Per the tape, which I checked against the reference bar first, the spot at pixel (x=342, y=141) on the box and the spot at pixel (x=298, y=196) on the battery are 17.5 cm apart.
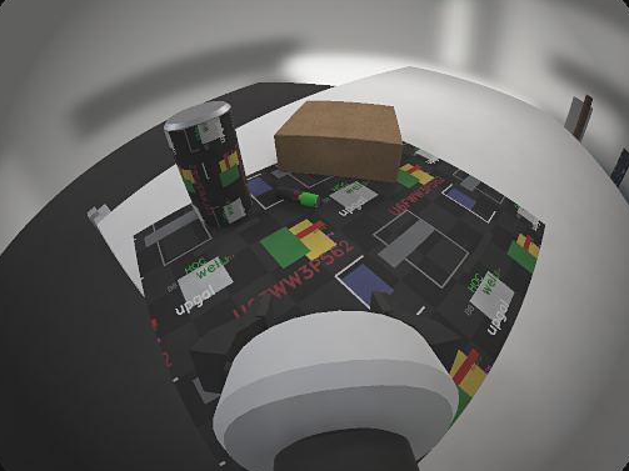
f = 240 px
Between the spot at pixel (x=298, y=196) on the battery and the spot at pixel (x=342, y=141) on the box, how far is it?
17.5 cm
